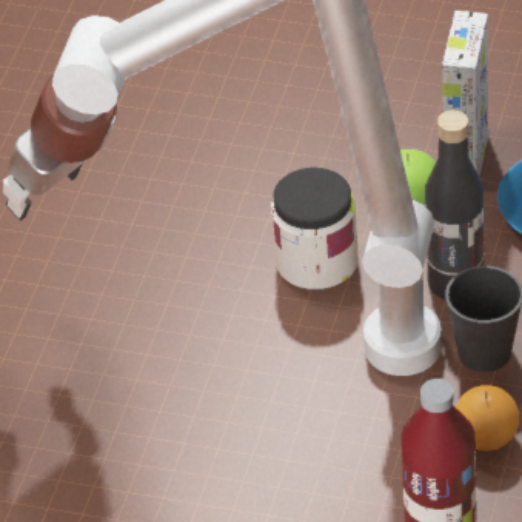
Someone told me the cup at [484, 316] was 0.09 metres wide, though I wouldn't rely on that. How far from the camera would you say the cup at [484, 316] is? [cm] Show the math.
Physical size ≈ 6.7 cm
Opposite edges: (451, 319), (518, 319)
Size in the image = 518 - 451 = 67 px
Focal length ≈ 2540 px
Distance from the camera = focal length * physical size / size in the image = 2540 * 6.7 / 67 = 254.0 cm
